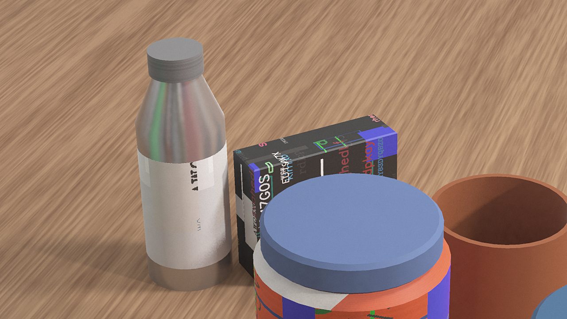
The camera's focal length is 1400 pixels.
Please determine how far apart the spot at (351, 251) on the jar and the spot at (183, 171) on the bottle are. approximately 7.4 in
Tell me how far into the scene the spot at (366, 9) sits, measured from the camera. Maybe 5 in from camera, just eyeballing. approximately 44.9 in
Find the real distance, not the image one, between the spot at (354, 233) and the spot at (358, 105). approximately 15.6 in
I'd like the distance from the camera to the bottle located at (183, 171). approximately 29.6 in
